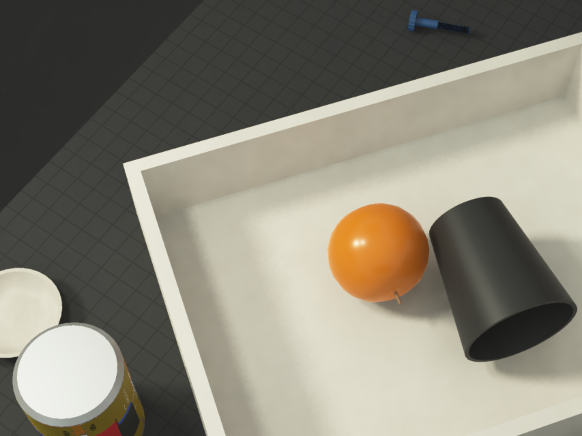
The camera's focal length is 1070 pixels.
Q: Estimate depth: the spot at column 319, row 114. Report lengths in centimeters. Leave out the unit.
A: 85.5
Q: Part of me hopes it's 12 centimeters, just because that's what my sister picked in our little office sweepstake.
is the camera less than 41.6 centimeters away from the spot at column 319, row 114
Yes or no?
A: no
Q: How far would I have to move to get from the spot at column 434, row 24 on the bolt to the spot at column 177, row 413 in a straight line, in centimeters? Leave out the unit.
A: 42.6
